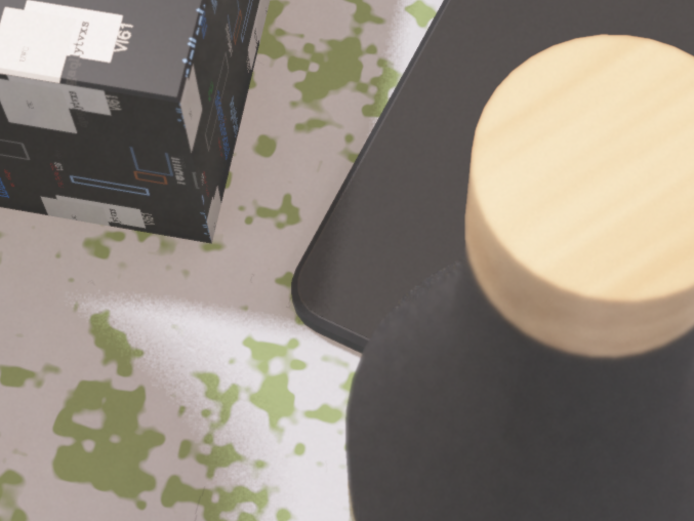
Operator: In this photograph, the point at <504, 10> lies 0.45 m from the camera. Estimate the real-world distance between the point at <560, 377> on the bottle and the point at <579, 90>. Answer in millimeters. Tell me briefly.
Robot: 35 millimeters
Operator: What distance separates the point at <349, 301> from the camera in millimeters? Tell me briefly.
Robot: It's 422 millimeters away.
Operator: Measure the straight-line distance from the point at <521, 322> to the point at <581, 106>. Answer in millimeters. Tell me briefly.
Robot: Straight line: 24 millimeters.
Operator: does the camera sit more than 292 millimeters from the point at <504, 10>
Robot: yep
